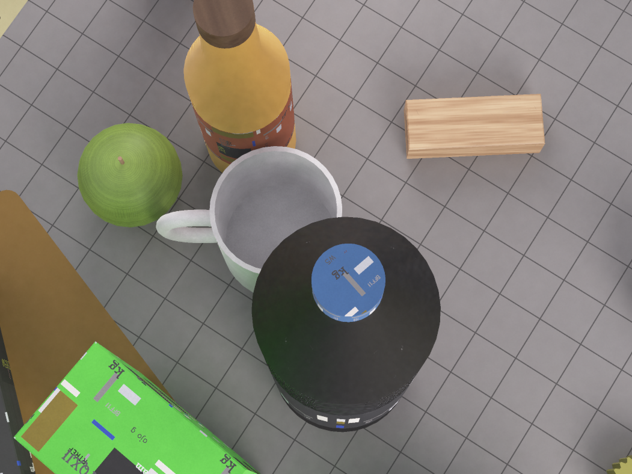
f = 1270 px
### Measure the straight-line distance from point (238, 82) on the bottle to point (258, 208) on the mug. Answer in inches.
6.7 in.

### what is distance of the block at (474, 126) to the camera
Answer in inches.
32.5 in.

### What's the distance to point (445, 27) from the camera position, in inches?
34 in.

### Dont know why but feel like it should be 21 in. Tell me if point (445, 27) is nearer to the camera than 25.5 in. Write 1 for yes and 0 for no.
0

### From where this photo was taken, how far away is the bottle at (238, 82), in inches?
26.7 in.

